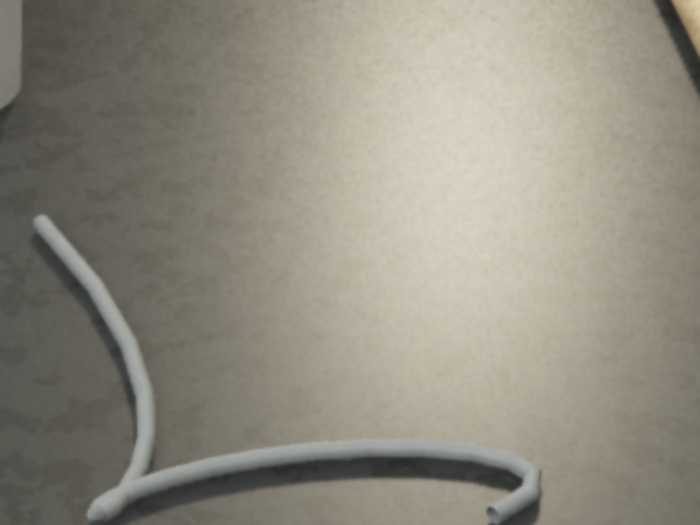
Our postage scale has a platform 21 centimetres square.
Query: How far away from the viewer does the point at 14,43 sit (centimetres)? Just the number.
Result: 81.7
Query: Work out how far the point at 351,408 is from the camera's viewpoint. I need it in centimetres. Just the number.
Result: 67.2
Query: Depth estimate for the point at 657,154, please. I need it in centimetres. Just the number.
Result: 79.3
